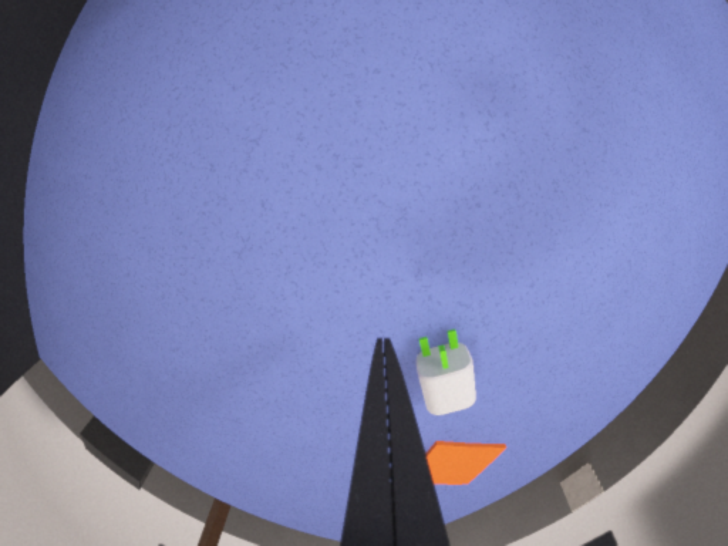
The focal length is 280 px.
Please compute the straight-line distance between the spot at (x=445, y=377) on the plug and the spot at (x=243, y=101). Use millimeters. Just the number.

232

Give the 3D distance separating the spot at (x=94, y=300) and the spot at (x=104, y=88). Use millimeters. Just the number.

225

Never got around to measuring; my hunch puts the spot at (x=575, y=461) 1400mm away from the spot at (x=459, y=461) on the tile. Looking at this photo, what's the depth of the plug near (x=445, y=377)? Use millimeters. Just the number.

182

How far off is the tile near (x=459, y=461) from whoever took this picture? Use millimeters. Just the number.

273

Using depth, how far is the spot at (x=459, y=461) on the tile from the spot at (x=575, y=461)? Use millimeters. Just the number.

2296

